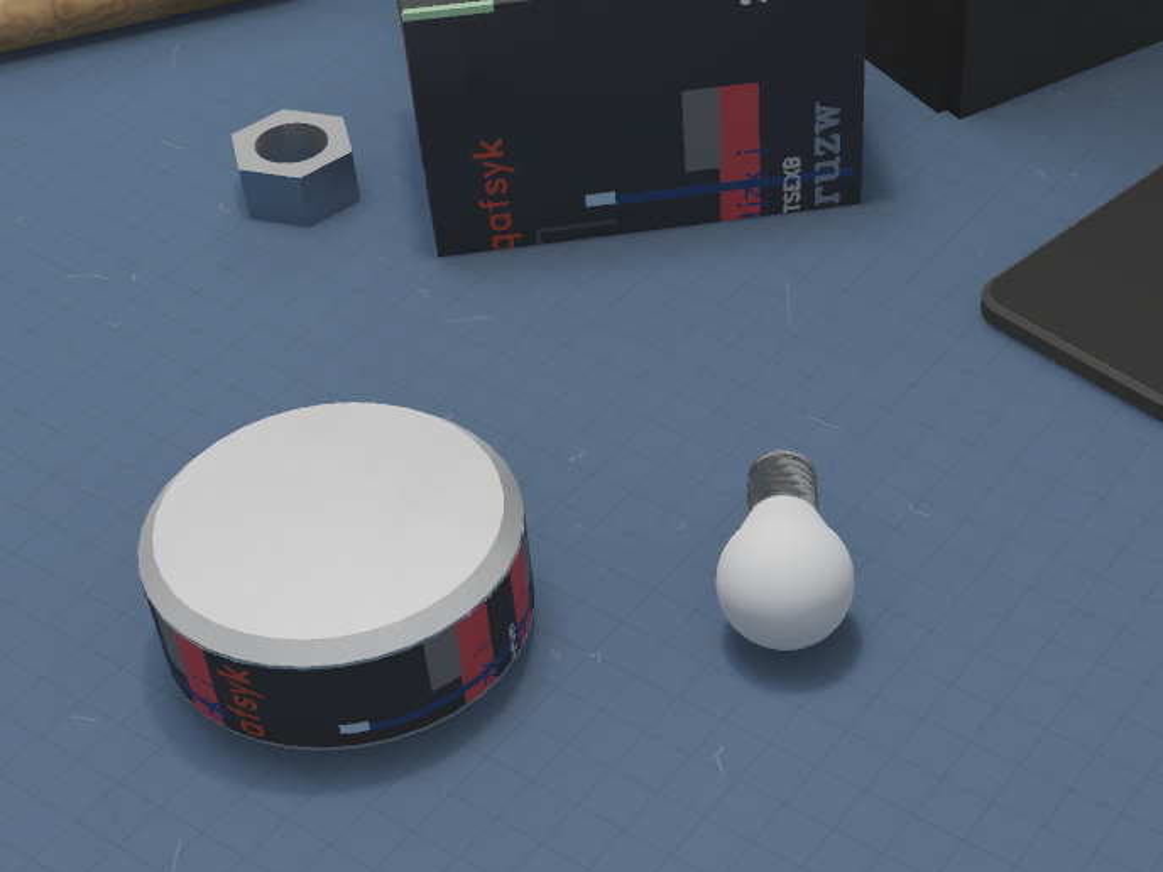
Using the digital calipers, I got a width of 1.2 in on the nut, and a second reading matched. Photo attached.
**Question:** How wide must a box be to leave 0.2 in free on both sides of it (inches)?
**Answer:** 1.6

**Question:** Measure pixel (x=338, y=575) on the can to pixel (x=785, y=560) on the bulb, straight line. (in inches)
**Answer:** 3.7

